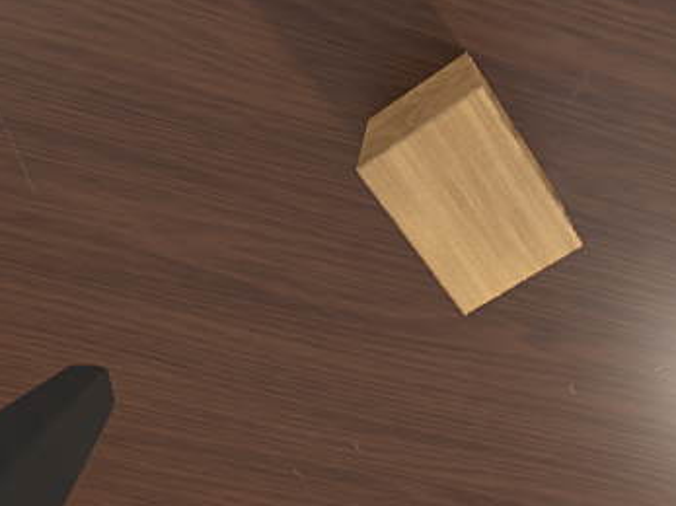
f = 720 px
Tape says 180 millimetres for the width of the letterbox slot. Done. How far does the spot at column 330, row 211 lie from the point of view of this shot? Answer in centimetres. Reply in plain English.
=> Roughly 25.6 cm from the viewpoint.
